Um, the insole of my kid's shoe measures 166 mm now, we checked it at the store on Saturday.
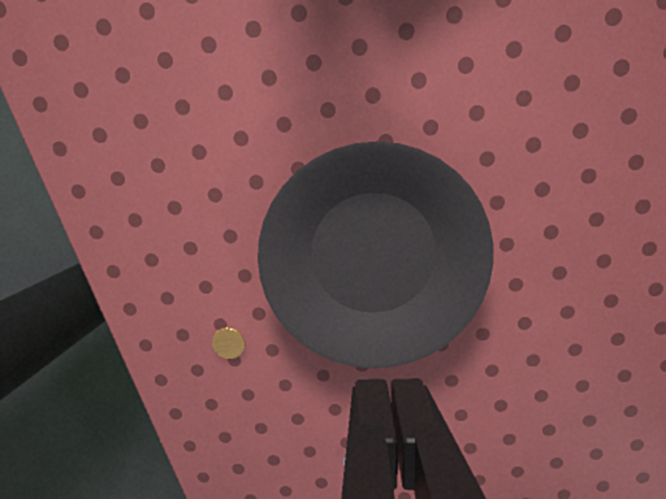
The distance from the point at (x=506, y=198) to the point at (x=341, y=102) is 117 mm.
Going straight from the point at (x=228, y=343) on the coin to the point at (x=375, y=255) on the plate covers 117 mm.
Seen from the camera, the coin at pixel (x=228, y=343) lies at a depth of 315 mm.
